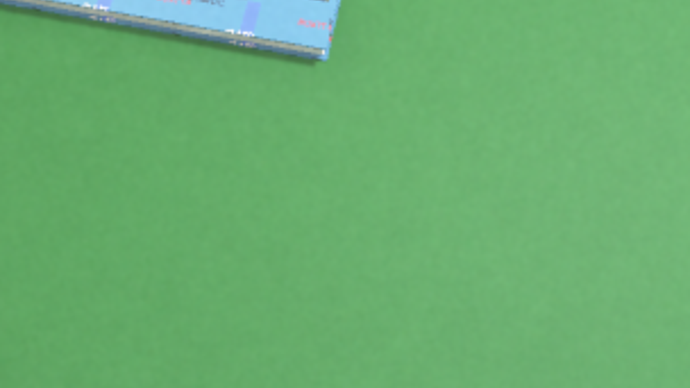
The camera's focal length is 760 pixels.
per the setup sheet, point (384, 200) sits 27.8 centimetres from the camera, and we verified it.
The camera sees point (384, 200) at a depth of 27.8 centimetres.
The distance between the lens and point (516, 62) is 29.9 centimetres.
